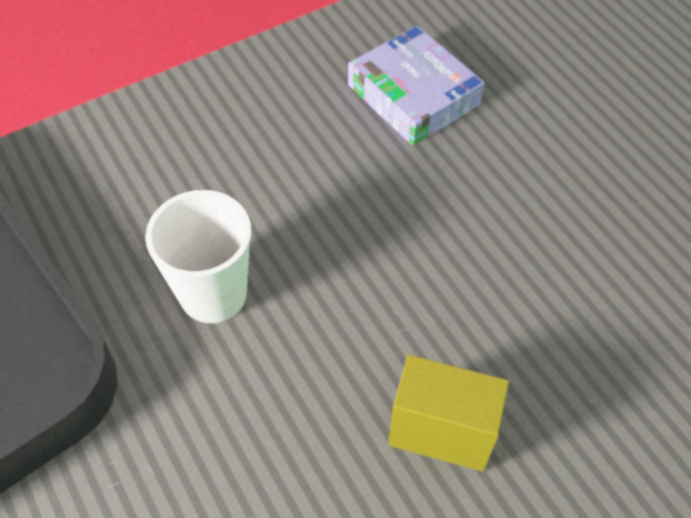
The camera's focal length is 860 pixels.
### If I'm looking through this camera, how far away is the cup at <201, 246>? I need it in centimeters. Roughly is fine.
63cm or so.

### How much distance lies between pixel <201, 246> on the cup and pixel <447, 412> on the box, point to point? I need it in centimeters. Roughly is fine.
approx 22cm

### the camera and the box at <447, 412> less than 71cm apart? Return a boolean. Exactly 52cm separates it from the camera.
True

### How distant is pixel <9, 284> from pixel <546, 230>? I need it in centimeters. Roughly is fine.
41cm

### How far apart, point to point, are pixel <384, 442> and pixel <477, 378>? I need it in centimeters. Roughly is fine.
9cm

